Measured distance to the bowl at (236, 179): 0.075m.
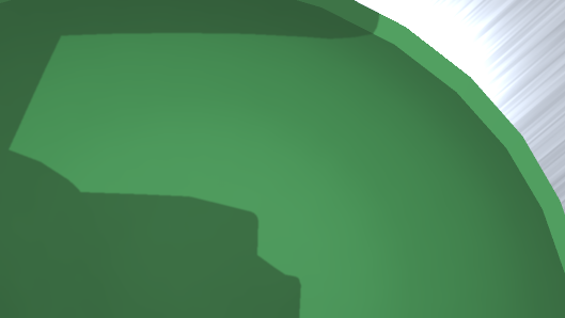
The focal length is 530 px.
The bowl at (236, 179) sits 0.075m from the camera.
